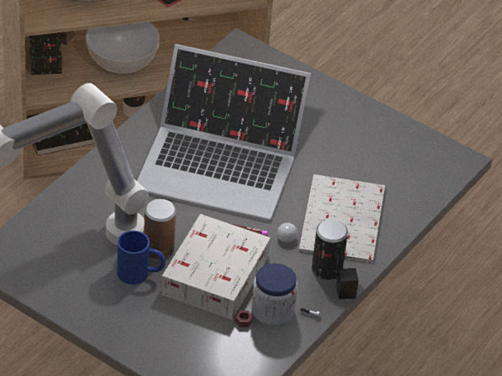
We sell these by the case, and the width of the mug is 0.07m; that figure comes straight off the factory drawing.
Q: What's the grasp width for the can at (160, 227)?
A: 0.05m wide.
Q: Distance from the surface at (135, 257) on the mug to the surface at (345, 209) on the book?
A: Straight line: 0.37m.
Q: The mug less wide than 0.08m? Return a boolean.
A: true
